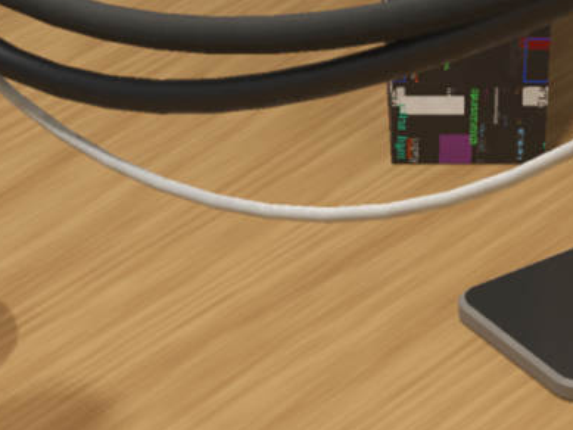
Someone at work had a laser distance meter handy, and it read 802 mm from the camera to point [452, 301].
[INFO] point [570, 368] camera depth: 767 mm
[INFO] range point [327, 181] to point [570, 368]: 111 mm
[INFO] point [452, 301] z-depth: 802 mm
